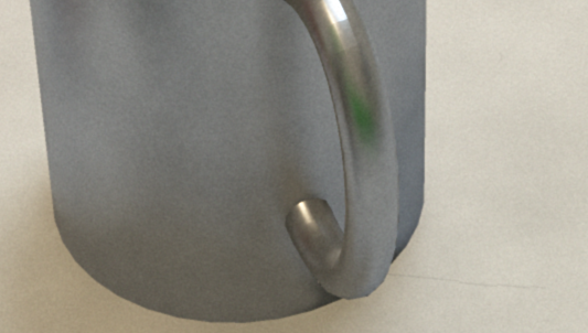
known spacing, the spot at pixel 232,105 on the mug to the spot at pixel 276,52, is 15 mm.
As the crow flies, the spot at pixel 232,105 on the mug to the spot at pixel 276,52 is 15 mm.
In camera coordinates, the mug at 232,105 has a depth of 537 mm.
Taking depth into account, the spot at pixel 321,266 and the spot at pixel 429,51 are 108 mm apart.
